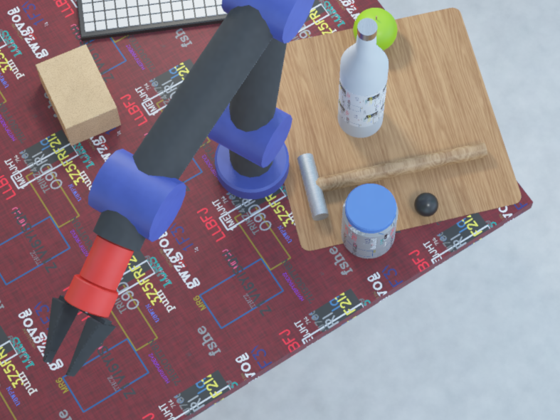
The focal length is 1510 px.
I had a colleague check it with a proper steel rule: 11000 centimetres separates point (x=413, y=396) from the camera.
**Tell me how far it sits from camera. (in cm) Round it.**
That 11000 centimetres doesn't fit this picture. I'd estimate 319 centimetres.

